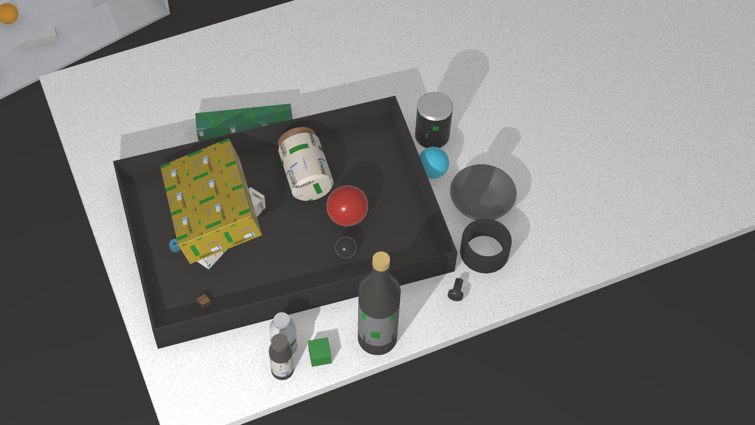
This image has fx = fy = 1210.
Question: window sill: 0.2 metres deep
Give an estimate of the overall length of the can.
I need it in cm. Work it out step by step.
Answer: Depth ~ 252.8 cm
Edge pixels: (431, 146), (436, 92)
Size in pixels = sqrt((436 - 431)**2 + (146 - 92)**2) = 54 px
Actual size = depth * size in pixels / focal length = 252.8 * 54 / 1210 = 11.3 cm
